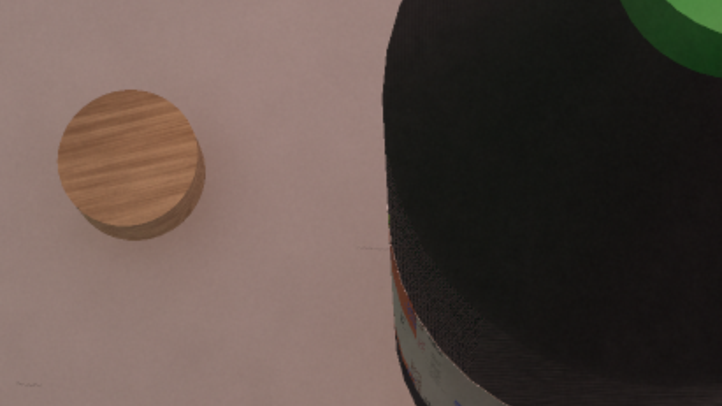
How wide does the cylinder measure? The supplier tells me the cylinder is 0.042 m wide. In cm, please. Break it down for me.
Real span ≈ 4.2 cm, as given
No estimate is needed, so the answer is 4.2 cm.
